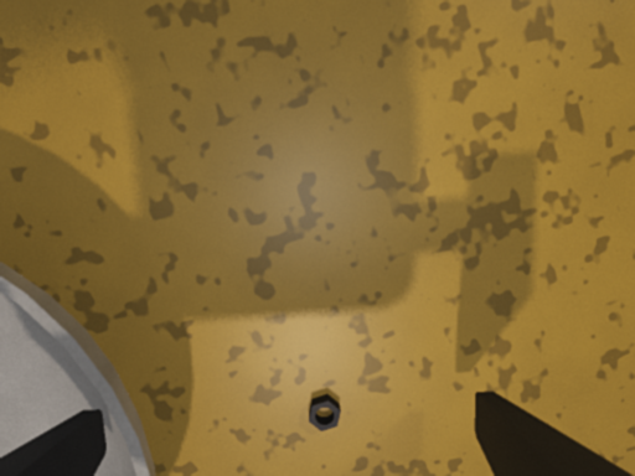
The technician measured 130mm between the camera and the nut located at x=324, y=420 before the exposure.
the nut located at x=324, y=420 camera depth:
130mm
